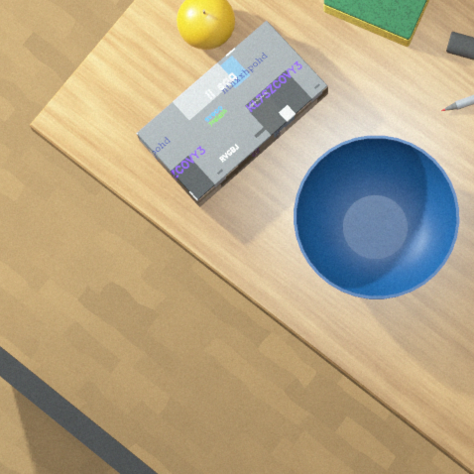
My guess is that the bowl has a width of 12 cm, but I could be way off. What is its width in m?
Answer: 0.17
